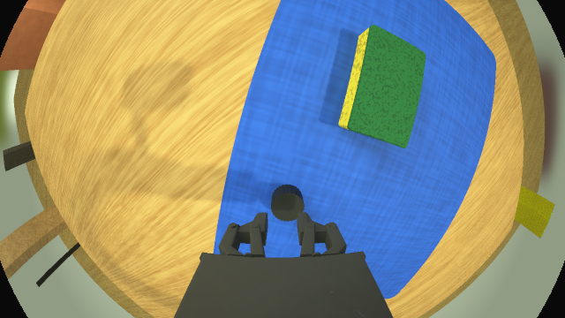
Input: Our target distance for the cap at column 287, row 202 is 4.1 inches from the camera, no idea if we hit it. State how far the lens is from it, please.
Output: 6.3 inches
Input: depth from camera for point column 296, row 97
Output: 6.1 inches
